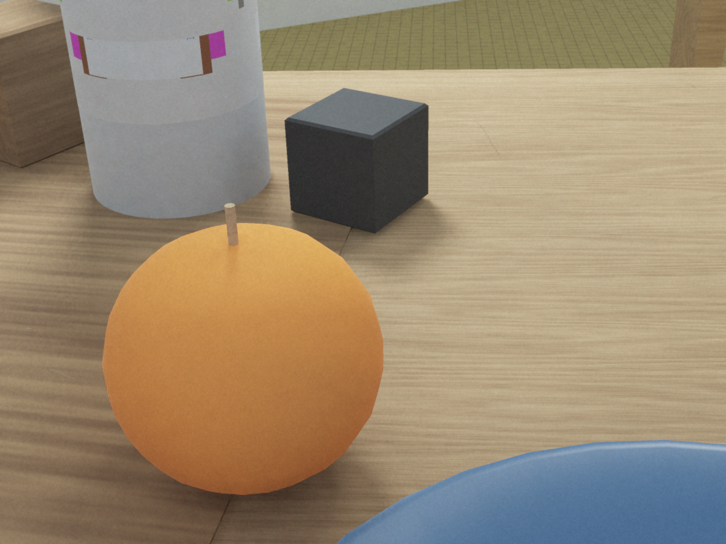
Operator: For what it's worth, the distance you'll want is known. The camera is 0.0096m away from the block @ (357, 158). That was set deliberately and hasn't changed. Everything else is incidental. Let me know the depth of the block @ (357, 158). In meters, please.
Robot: 0.0096m can't be right. It looks like about 0.377m.
